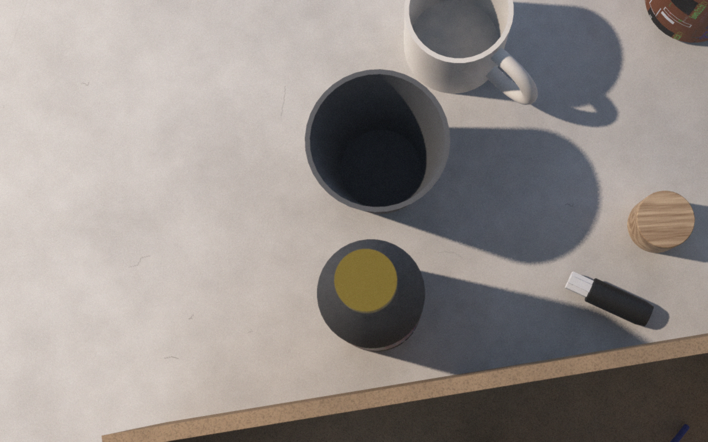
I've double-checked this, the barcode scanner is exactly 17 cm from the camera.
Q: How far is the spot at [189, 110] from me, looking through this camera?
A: approx. 82.1 cm
